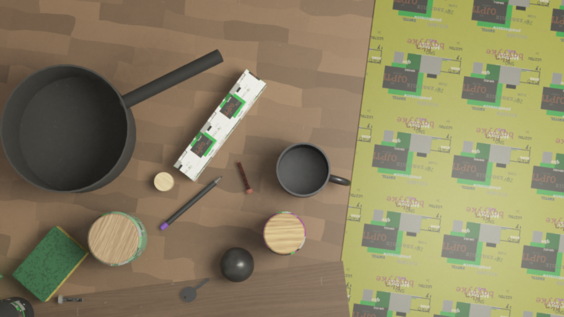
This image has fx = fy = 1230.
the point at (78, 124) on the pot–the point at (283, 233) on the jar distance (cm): 40
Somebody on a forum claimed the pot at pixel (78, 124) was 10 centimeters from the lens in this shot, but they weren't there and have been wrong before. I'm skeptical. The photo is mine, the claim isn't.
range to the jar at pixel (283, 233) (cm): 187
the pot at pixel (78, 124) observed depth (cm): 201
